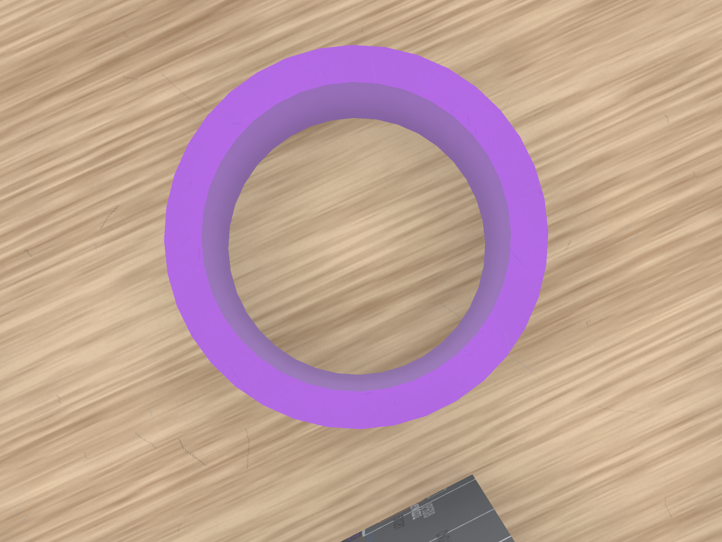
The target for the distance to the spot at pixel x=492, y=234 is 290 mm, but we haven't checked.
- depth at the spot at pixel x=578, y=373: 280 mm
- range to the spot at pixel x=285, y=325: 280 mm
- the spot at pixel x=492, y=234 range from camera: 264 mm
